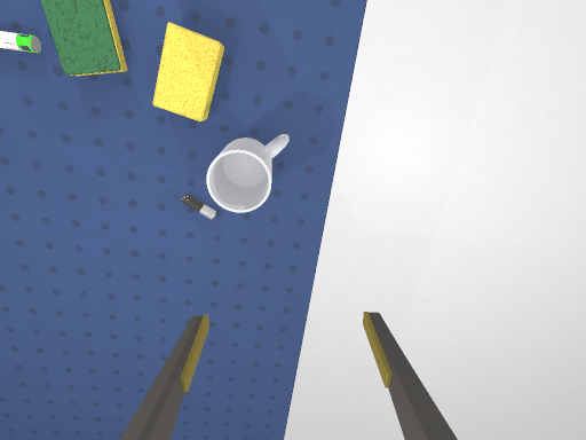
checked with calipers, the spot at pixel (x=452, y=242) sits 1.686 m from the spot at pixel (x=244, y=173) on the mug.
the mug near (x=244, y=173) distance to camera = 0.547 m.
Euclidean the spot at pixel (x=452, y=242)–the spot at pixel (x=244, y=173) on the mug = 1.686 m.
